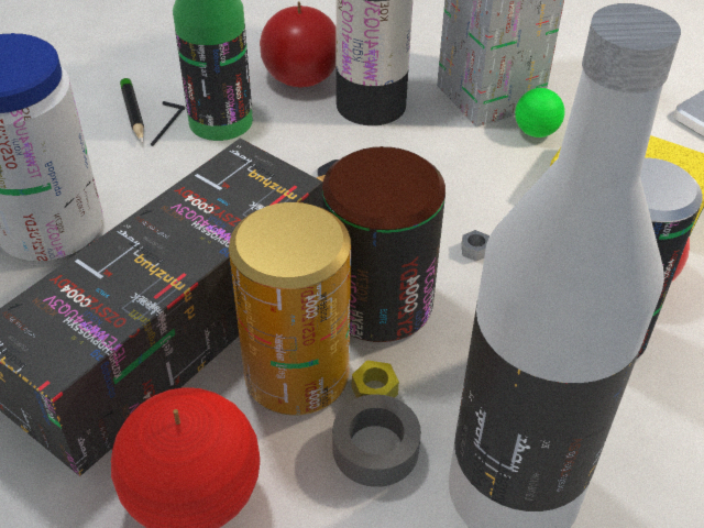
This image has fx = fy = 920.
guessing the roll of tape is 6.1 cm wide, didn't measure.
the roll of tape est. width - 5 cm
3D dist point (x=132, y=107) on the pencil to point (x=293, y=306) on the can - 35.1 cm
